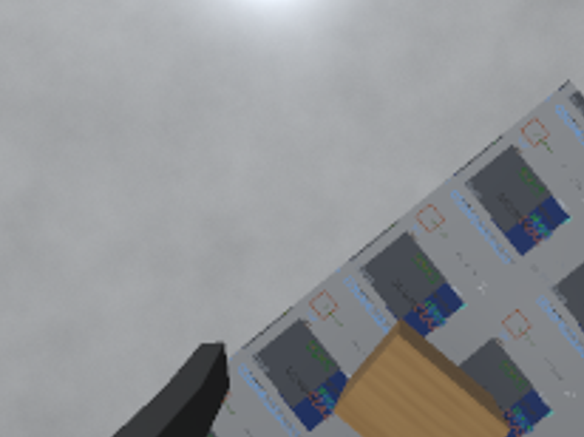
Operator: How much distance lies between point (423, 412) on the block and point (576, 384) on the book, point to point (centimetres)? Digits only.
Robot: 8
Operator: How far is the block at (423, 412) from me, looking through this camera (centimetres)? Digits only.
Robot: 22
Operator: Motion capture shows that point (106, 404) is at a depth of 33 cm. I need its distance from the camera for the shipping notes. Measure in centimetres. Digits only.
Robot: 33
